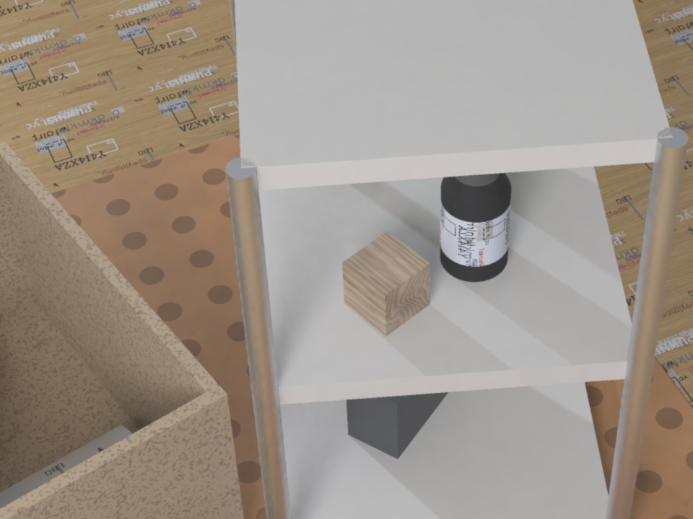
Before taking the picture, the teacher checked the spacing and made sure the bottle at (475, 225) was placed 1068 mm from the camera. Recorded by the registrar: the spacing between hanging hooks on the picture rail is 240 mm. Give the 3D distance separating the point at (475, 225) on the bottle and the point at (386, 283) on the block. 67 mm
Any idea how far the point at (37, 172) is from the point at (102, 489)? 1563 mm
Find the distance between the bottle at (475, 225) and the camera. 1068 mm
